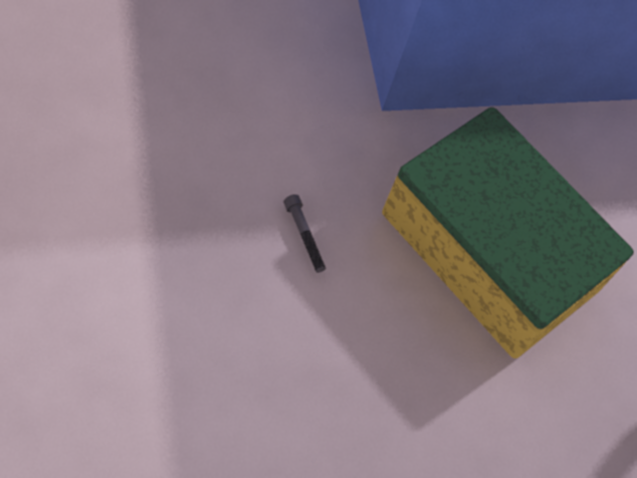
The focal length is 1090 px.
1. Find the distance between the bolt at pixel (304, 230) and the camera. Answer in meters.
0.47
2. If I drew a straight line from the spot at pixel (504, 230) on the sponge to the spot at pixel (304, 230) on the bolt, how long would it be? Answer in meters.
0.086
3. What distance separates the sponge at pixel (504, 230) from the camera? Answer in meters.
0.447
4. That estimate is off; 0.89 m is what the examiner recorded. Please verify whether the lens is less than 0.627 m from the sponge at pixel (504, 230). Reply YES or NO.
NO
